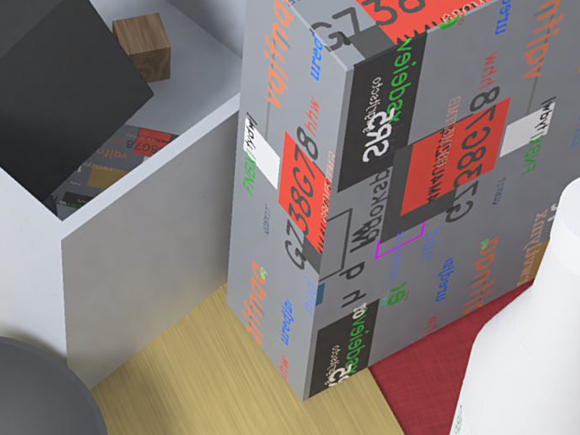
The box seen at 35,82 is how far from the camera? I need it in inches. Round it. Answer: Approximately 32 inches.
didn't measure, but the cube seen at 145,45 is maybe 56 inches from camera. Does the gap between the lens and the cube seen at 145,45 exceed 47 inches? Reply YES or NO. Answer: NO
